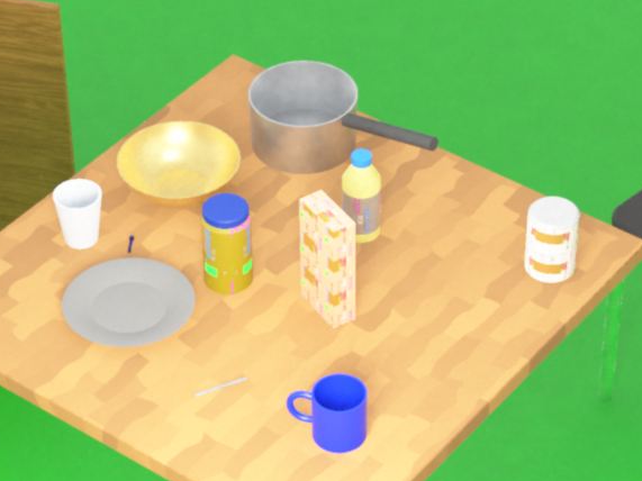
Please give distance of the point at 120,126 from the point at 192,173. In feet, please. approximately 5.4 feet
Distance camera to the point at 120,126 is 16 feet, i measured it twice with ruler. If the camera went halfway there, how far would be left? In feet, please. 8 feet
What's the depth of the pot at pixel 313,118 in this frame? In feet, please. approximately 11.5 feet
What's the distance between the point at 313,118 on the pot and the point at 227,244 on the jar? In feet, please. approximately 1.3 feet
